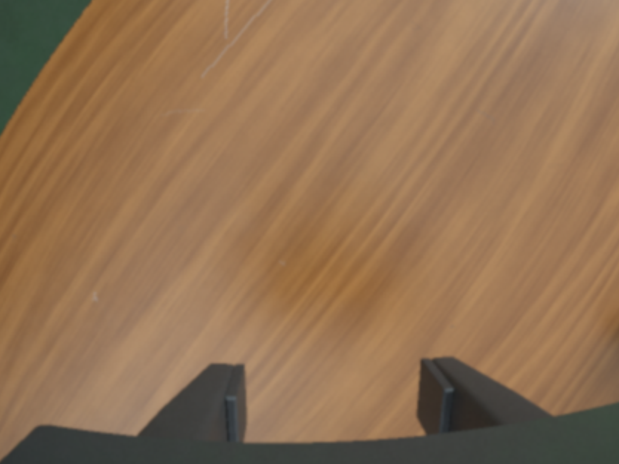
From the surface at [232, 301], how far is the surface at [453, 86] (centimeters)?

10.7 centimetres

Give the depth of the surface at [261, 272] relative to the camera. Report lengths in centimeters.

15.8 centimetres

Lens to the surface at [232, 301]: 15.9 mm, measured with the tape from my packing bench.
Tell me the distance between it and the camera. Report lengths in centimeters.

I think there's been a mix-up: it looks like 15.9 centimetres, not 15.9 mm.

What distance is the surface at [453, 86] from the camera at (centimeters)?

15.4 centimetres

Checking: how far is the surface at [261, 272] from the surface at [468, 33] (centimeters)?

11.2 centimetres

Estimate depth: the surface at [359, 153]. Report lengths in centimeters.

15.5 centimetres

